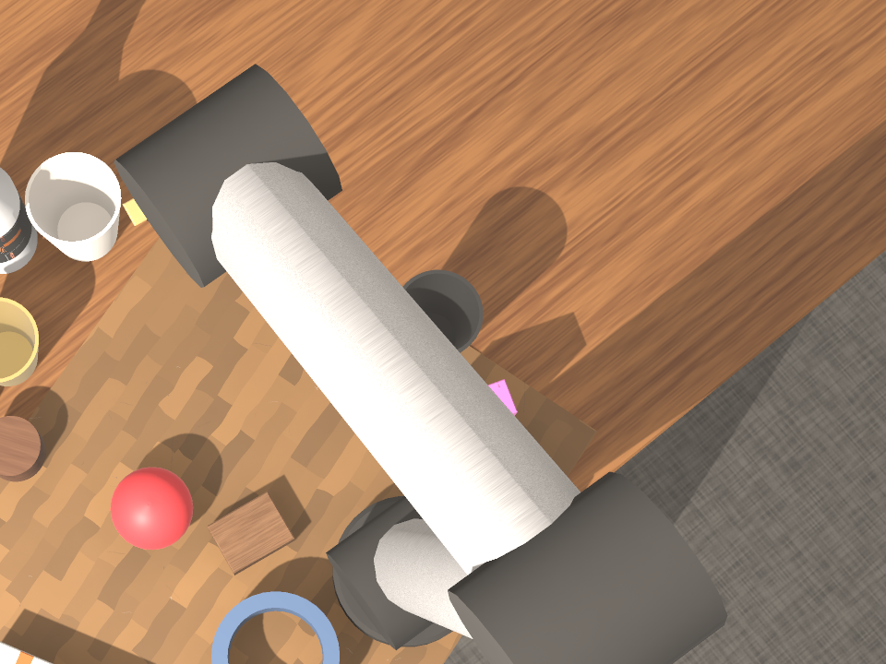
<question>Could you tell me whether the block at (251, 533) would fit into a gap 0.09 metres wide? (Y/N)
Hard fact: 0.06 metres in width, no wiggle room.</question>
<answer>Y</answer>
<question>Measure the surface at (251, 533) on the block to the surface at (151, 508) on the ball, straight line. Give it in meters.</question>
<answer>0.1 metres</answer>
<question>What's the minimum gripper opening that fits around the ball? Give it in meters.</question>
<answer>0.07 metres</answer>
